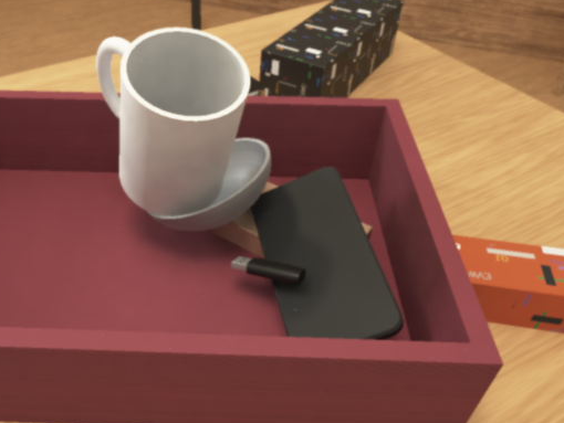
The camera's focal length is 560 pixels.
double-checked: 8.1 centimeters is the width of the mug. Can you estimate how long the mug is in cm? around 12.4 centimeters
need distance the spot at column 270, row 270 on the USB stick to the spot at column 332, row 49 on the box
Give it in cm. around 30 centimeters
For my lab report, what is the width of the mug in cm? 8.1 centimeters
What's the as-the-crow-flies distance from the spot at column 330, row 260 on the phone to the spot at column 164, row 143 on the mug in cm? around 14 centimeters
